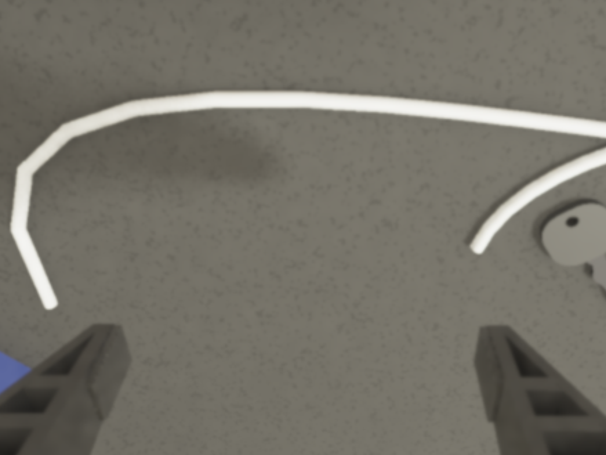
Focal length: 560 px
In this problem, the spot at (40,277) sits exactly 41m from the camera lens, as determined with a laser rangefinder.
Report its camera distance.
41m can't be right. It looks like about 0.188m.
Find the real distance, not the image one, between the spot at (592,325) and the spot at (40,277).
I get 0.184m.
